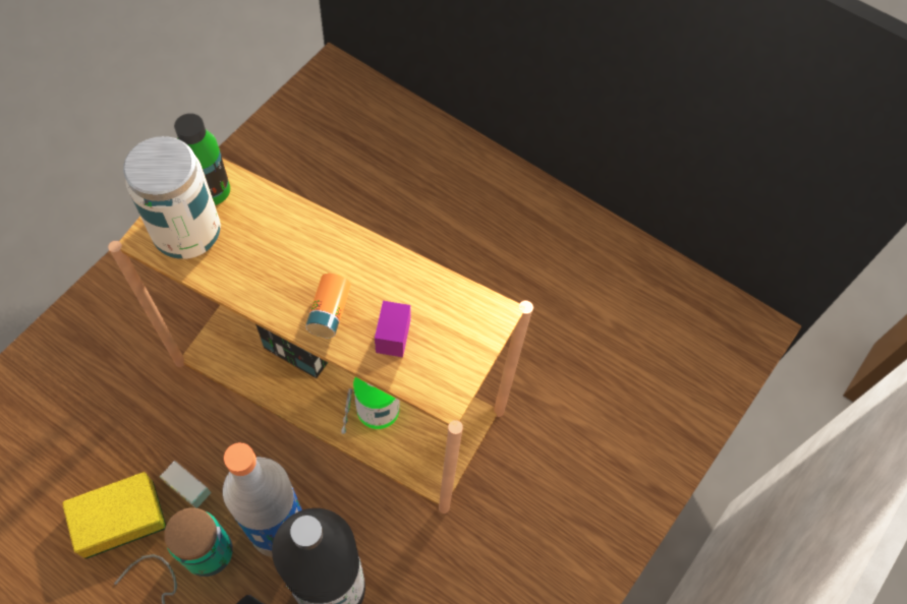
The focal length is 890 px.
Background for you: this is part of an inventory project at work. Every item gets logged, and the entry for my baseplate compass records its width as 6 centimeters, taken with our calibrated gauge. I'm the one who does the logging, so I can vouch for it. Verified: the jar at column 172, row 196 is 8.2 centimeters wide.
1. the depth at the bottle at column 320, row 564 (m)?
0.964
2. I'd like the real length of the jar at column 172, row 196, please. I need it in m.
0.146
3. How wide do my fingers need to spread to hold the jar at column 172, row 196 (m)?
0.082
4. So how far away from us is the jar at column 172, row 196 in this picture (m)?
0.953
